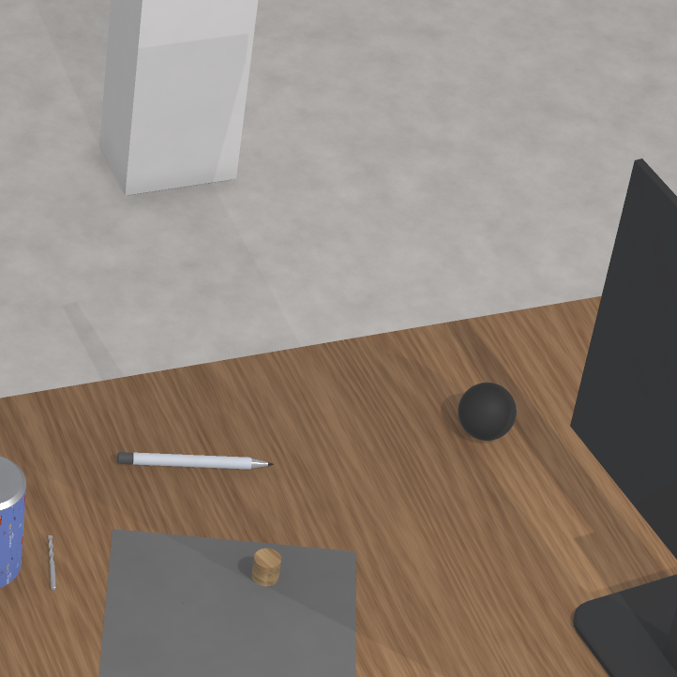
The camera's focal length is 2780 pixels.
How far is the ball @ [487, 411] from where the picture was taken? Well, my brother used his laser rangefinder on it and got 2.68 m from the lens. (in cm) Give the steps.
Distance from the camera = 268.0 cm (as stated)
No estimate is needed, so the answer is 268.0 cm.
